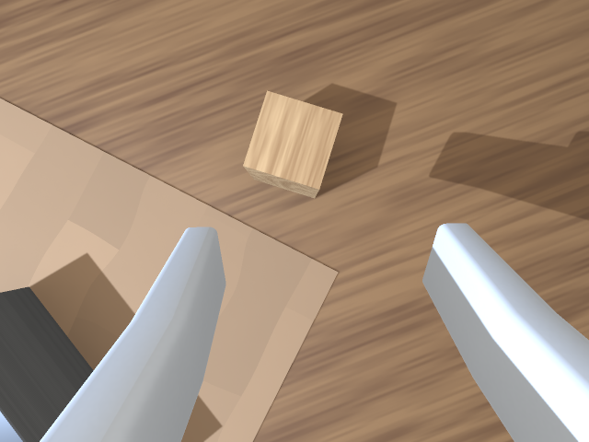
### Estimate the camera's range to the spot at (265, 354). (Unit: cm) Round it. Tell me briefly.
Looks like 20 centimeters.

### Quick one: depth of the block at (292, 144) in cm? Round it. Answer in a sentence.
I'd estimate 16 centimeters.

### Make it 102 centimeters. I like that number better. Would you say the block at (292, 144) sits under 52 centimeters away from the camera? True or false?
true

